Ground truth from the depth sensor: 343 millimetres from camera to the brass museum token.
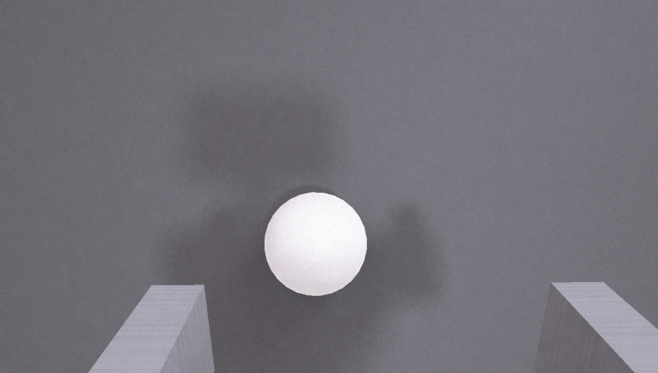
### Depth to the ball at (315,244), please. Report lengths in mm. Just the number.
153

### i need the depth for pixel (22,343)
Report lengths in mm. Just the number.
187

